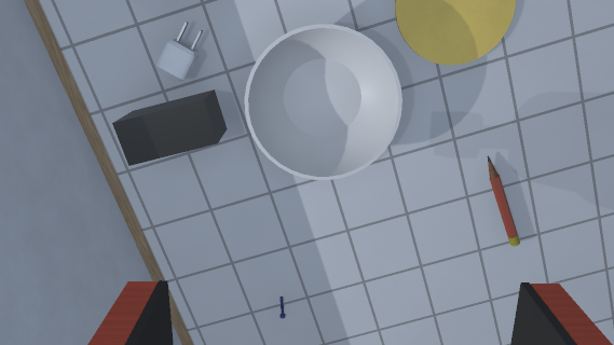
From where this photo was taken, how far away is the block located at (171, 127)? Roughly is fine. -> 40 cm
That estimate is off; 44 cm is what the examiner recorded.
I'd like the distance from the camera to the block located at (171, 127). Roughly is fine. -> 44 cm
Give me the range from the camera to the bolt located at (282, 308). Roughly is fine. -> 55 cm
